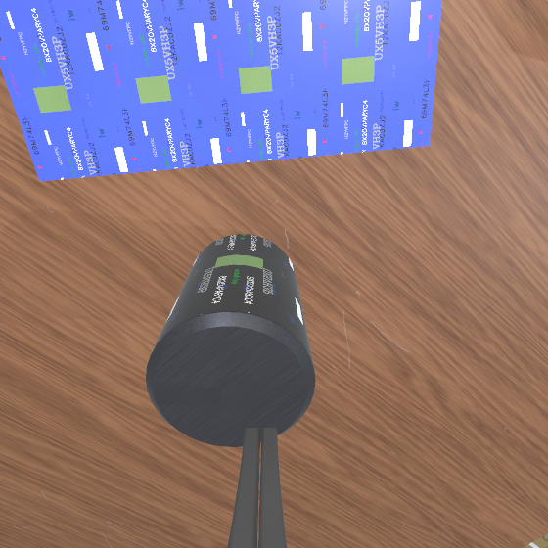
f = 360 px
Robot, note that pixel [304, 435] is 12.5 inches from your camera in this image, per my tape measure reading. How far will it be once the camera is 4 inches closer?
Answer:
8.5 inches
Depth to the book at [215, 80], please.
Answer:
~7.6 inches
